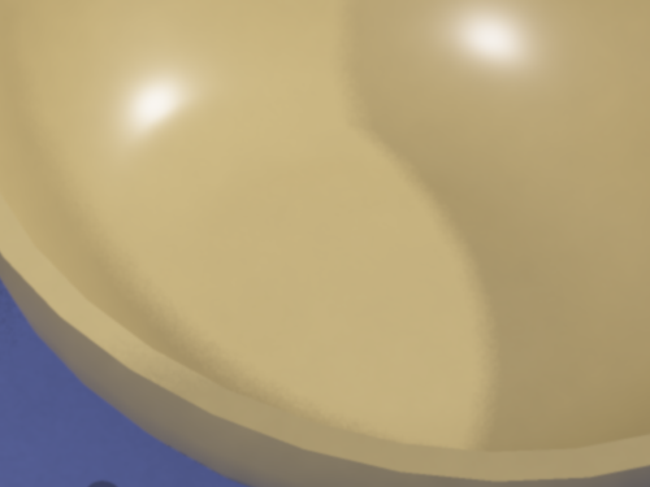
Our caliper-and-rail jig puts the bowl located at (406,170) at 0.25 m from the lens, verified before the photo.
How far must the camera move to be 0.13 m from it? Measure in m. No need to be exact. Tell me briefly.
That comes to 0.12 m.
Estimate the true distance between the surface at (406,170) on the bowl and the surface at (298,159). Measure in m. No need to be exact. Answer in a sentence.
The 3D distance between the surface at (406,170) on the bowl and the surface at (298,159) comes to 0.01 m.
